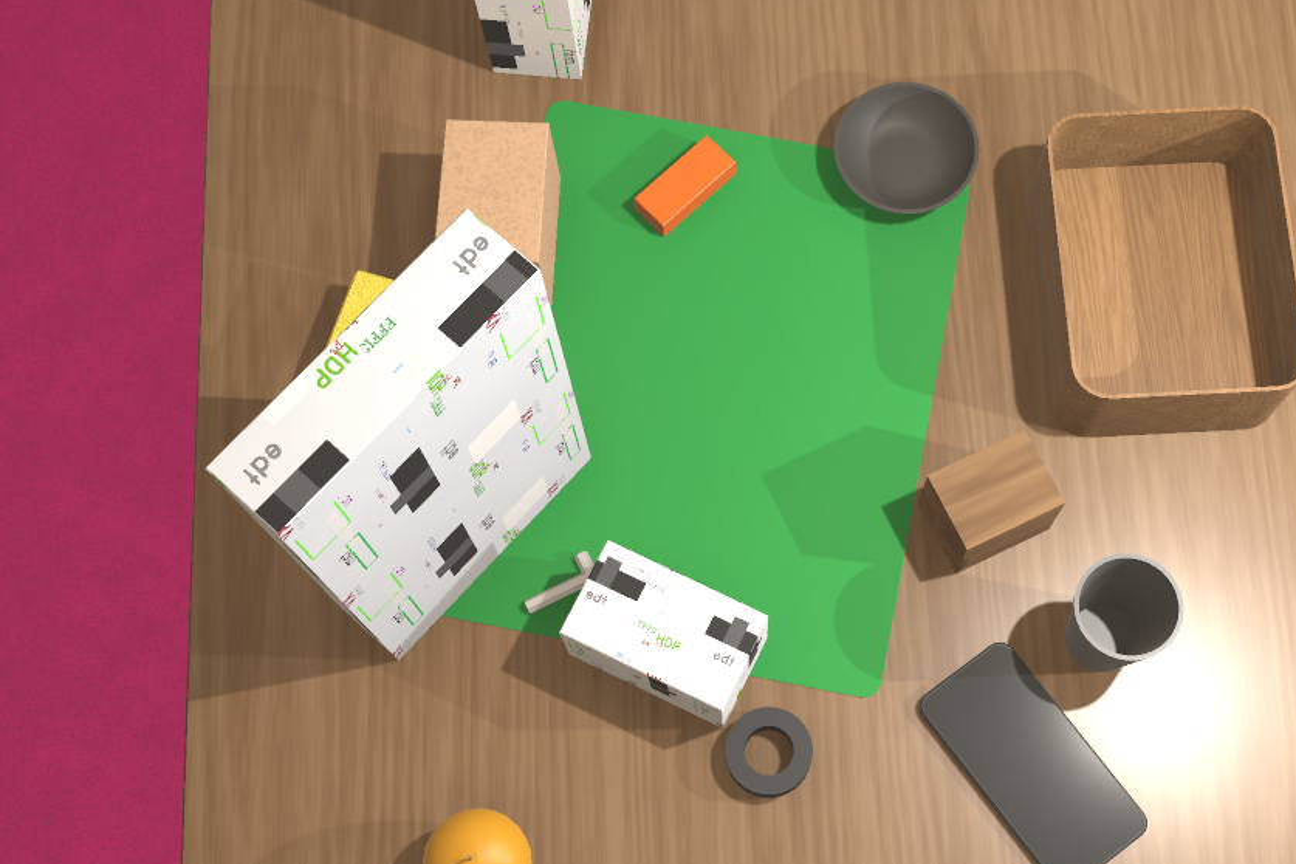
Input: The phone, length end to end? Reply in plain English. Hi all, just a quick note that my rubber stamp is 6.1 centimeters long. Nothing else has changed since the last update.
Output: 15.5 centimeters, roughly.
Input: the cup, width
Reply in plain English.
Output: 7.3 centimeters wide.
